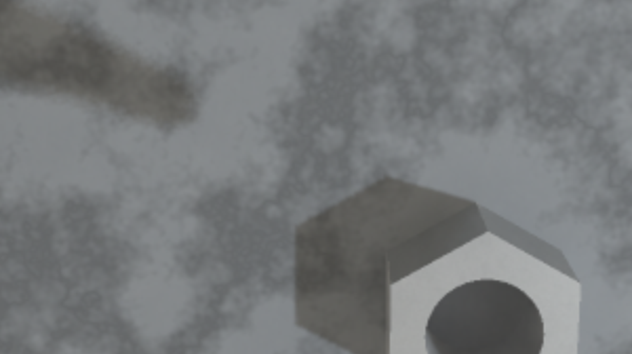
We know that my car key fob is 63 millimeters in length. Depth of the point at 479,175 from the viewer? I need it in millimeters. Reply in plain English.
Roughly 227 millimeters from the viewpoint.
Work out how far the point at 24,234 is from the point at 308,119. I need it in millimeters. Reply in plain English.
Somewhere around 65 millimeters.
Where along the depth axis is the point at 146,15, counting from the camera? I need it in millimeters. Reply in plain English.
I'd estimate 220 millimeters.
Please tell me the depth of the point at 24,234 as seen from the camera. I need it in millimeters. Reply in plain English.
233 millimeters.
